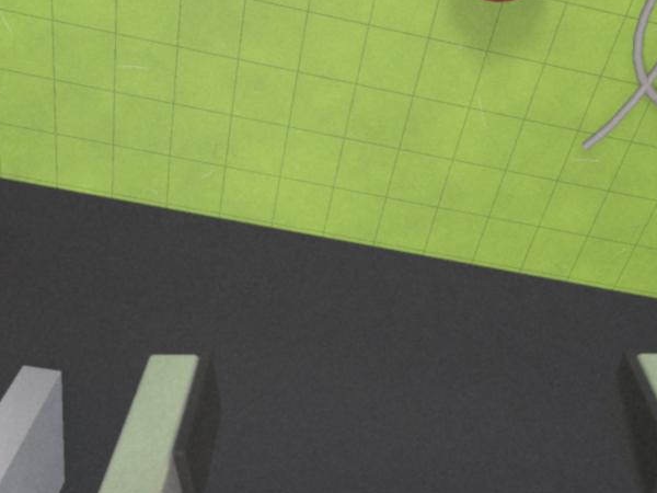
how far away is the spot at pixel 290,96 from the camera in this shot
0.417 meters or so.
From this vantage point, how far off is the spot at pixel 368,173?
The spot at pixel 368,173 sits about 0.443 meters away.
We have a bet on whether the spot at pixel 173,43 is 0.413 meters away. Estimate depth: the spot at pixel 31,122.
Depth: 0.434 meters.
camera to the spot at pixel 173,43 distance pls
Depth: 0.402 meters.
